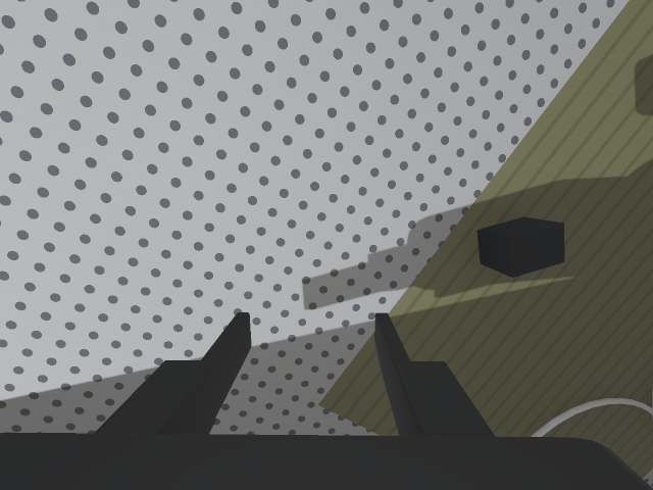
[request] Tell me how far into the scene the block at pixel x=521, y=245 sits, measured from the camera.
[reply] approx. 16.1 centimeters
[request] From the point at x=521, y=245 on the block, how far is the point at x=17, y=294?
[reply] approx. 29.5 centimeters
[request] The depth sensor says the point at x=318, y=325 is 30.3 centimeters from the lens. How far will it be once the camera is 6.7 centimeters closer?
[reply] 23.6 centimeters
